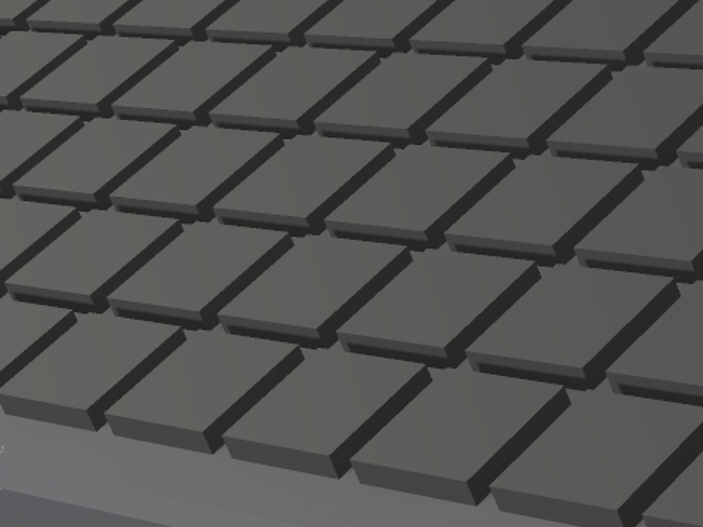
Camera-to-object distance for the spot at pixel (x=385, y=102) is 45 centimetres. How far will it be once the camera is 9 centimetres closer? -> 36 centimetres
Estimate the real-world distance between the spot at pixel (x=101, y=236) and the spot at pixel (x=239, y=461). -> ~6.8 centimetres
